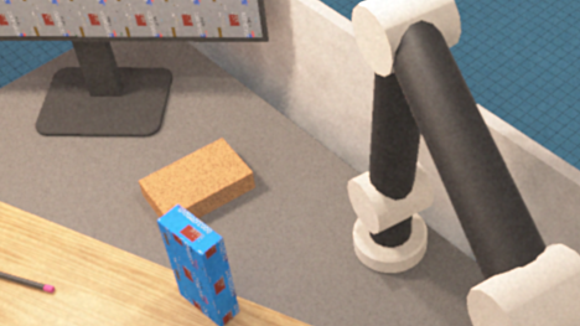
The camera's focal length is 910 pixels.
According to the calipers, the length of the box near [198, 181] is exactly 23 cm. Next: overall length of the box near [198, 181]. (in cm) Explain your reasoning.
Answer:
Real span ≈ 23.0 cm (from the question)
There's nothing to calculate: the length is 23.0 cm.
